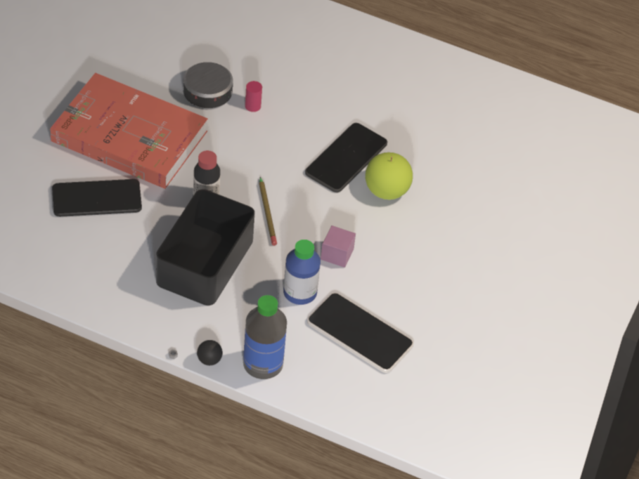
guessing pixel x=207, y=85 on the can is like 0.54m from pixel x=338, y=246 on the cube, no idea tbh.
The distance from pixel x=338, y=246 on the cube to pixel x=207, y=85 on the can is 0.41m.
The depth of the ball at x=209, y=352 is 3.12m.
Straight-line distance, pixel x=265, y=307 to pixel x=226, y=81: 0.59m.
